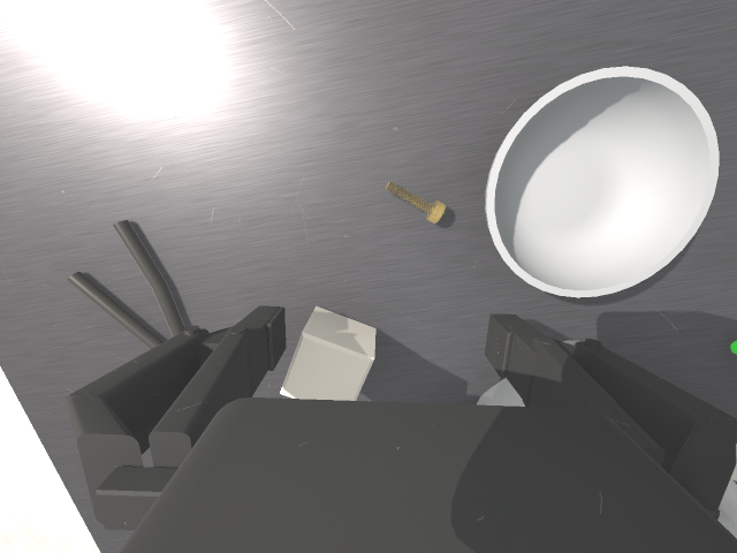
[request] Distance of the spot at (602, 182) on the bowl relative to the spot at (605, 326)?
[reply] ~72mm
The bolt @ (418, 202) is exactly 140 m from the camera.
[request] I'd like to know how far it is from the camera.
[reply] Roughly 141mm. The 140 m figure must have the wrong number or unit.
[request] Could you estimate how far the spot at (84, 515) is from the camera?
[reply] ~211mm
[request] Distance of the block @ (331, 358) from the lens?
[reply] ~134mm
